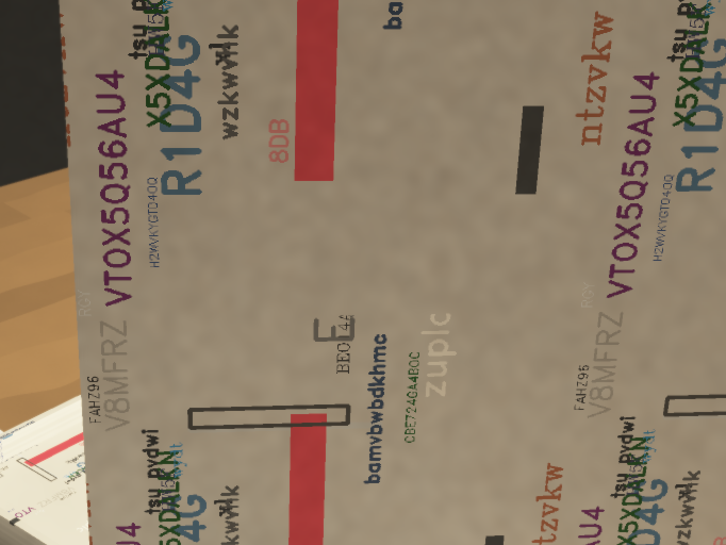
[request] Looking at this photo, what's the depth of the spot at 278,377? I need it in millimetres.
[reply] roughly 365 mm
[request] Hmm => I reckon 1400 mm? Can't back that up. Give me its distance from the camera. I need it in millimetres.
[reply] roughly 365 mm
